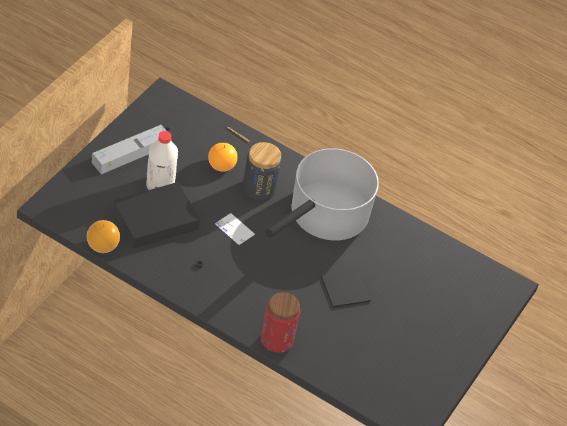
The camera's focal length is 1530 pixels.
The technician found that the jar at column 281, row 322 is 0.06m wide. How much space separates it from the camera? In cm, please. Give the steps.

Physical size ~ 6.0 cm (as stated)
Endpoints: (264, 319), (296, 325)
Size in pixels = sqrt((296 - 264)**2 + (325 - 319)**2) = 33 px
Depth = focal length * physical size / size in pixels = 1530 * 6.0 / 33 = 278.2 cm
